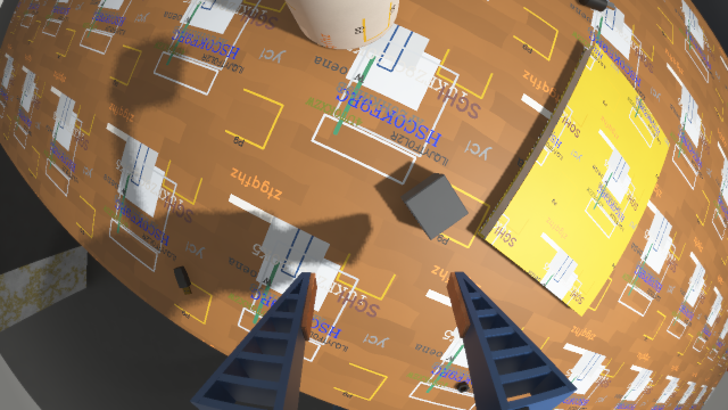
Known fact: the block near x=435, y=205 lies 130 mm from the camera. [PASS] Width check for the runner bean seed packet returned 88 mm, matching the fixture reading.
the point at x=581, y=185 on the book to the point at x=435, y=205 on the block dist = 94 mm
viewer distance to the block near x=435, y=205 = 130 mm
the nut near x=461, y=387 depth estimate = 169 mm
